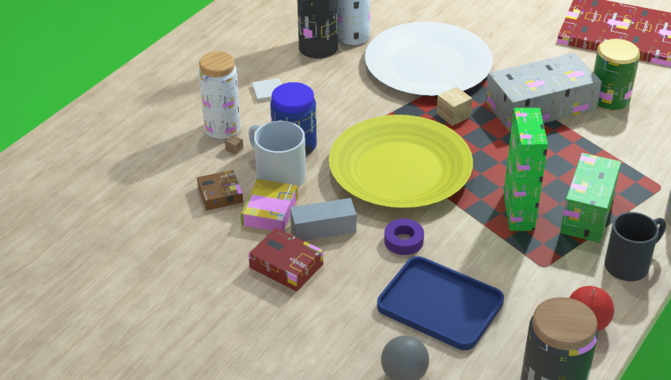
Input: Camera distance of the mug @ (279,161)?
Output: 6 ft.
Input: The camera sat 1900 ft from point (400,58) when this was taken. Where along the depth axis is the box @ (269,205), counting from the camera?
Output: 6 ft.
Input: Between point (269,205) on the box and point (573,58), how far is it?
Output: 2 ft.
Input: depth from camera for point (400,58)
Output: I think there's been a mix-up: it looks like 7 ft, not 1900 ft.
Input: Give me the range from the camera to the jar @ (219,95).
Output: 6 ft.
